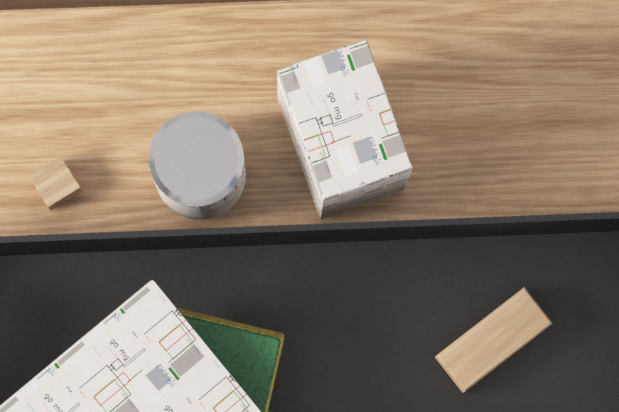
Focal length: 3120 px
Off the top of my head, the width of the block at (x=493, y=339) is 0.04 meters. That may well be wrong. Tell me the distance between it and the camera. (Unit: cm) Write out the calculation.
True size ≈ 3.3 cm
Endpoints: (479, 321), (507, 357)
Size in the image = √((507 − 479)² + (357 − 321)²) = 46 px
Depth = focal length × true size ÷ size in the image = 3120 × 3.3 ÷ 46 = 223.8 cm
